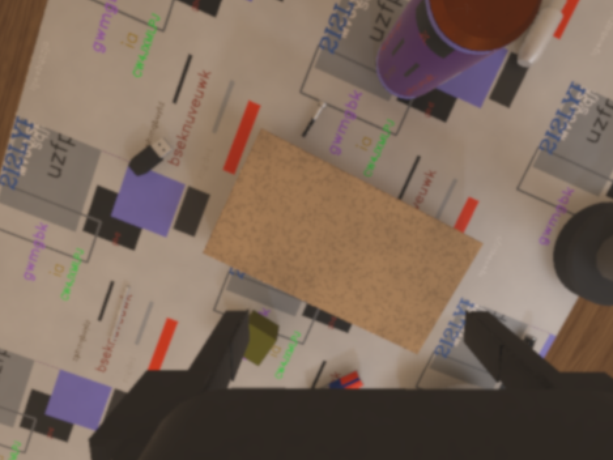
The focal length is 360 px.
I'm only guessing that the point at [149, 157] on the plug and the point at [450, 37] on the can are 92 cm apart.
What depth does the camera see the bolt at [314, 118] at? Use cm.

Approximately 29.2 cm

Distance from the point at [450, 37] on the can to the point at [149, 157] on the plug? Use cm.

Approximately 23.4 cm

